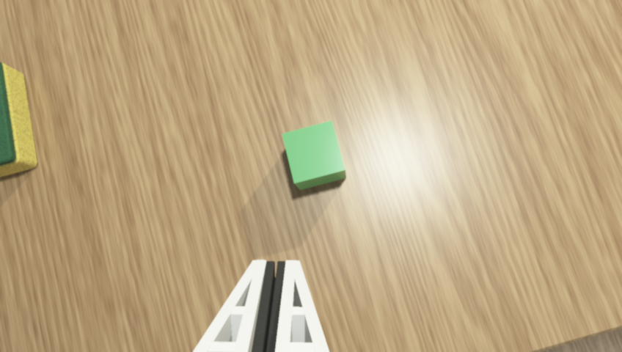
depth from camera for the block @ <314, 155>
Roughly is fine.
28 cm

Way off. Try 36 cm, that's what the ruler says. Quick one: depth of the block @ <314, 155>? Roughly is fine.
36 cm

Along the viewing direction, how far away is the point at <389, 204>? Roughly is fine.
39 cm

